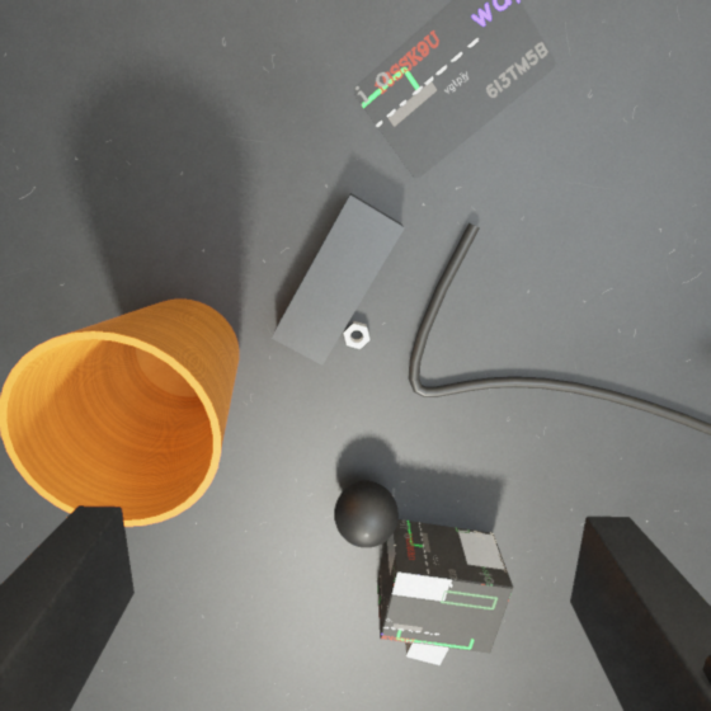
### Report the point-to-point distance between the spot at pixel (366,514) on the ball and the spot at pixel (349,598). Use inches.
4.1

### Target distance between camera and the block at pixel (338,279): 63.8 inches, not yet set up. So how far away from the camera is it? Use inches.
10.9

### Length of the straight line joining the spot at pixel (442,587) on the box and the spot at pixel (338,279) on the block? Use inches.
7.4

